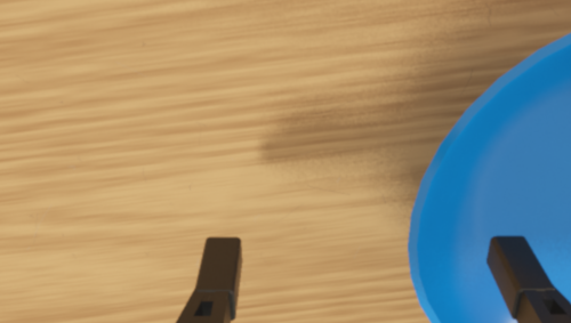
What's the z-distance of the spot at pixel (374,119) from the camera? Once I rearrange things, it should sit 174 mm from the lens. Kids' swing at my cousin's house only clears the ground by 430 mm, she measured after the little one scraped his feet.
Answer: Its depth is about 211 mm.
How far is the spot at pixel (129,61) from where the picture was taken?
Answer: 200 mm or so.
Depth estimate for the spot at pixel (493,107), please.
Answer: Roughly 192 mm from the viewpoint.
